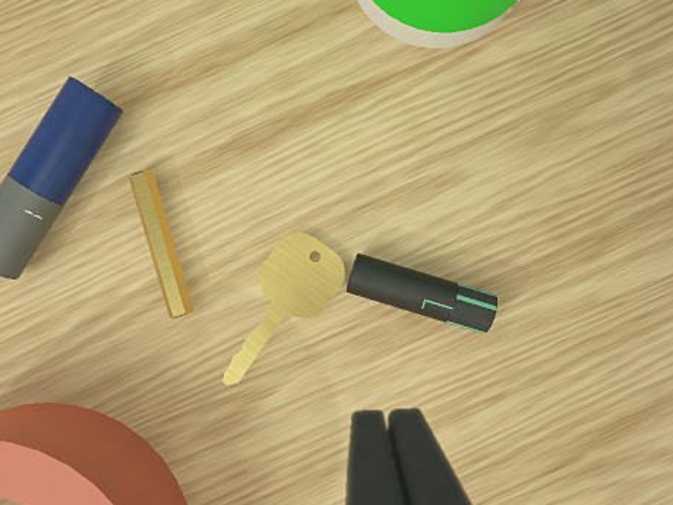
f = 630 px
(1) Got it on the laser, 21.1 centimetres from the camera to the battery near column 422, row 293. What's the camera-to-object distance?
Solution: 21.1 centimetres
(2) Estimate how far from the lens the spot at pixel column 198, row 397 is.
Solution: 22.3 centimetres
